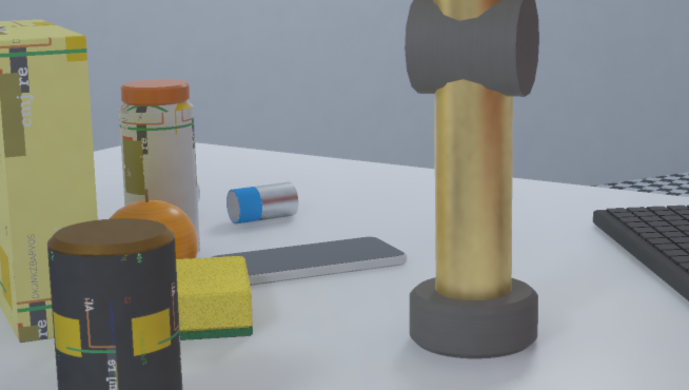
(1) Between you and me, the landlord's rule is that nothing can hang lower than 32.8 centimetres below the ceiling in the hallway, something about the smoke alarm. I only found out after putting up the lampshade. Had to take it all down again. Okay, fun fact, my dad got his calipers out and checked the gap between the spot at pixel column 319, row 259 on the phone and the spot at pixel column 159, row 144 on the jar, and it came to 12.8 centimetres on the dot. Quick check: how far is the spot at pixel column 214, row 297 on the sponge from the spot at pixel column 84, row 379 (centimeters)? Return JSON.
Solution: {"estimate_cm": 17.5}
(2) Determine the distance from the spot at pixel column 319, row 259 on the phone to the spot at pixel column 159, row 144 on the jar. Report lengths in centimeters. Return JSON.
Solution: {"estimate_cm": 12.8}
